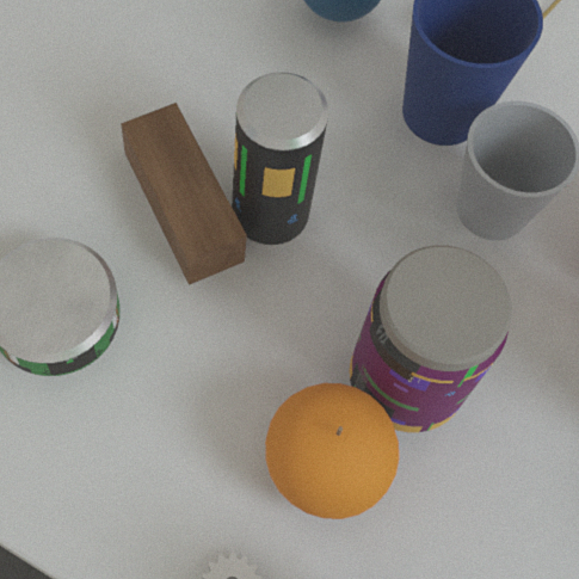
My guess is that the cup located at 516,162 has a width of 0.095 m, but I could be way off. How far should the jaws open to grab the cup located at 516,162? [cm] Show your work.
Depth ≈ 66.8 cm
Opposite edges: (458, 214), (558, 115)
Size in the image = √((558 - 458)² + (214 - 115)²) = 141 px
Focal length ≈ 1030 px
Real size = depth × size in the image / focal length = 66.8 × 141 / 1030 = 9.1 cm
